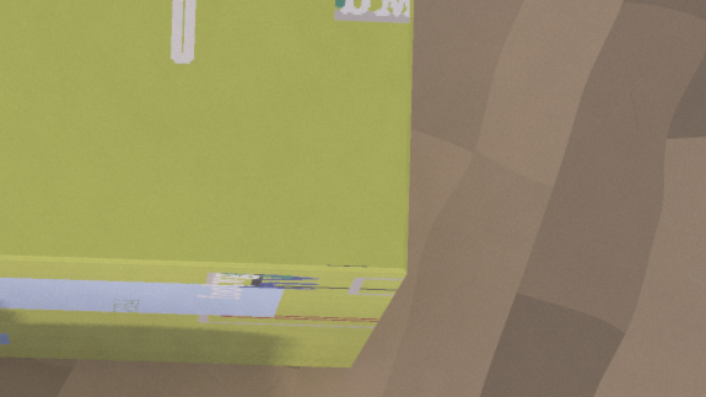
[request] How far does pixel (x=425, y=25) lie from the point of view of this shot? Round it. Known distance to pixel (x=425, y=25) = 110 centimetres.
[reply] The stated value is 110 centimetres.
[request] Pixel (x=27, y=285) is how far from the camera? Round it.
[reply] Depth: 92 centimetres.
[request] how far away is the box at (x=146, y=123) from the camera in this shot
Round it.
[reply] That's 88 centimetres.
